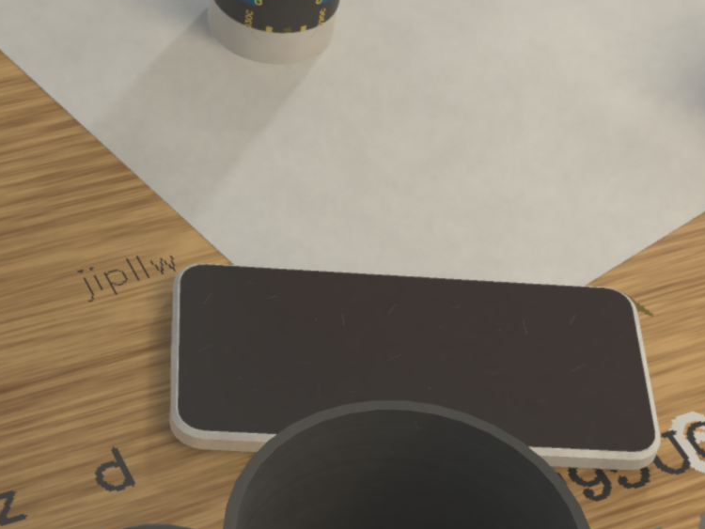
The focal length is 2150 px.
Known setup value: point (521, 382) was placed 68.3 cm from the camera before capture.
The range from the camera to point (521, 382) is 68.3 cm.
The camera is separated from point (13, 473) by 64.2 cm.
